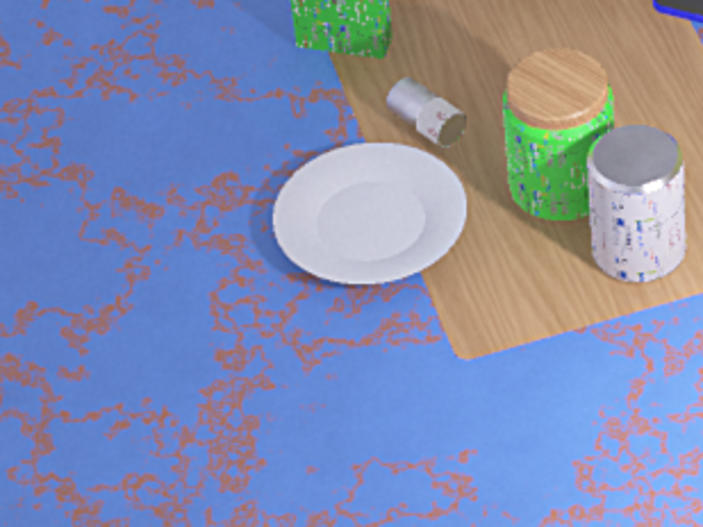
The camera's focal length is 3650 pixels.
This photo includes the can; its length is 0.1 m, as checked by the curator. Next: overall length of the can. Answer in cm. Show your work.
Actual span = 10.0 cm (as stated)
So the length is 10.0 cm.
